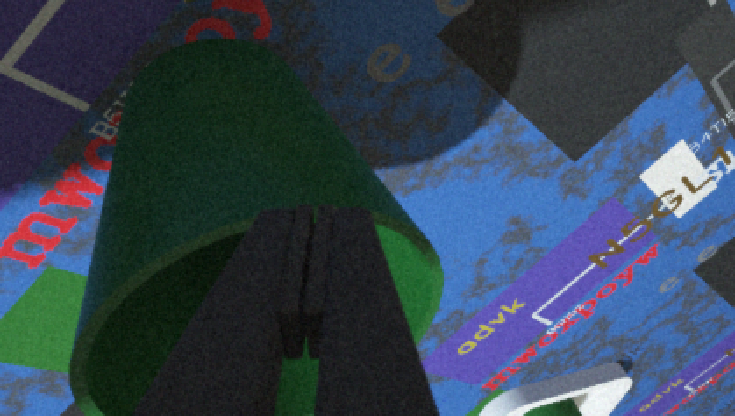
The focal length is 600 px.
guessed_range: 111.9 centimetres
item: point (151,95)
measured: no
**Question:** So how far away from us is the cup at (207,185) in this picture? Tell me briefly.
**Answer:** Somewhere near 12.7 centimetres.

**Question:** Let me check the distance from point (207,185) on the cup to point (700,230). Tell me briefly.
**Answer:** ~37.4 centimetres

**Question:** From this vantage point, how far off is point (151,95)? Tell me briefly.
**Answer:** Roughly 16.8 centimetres.

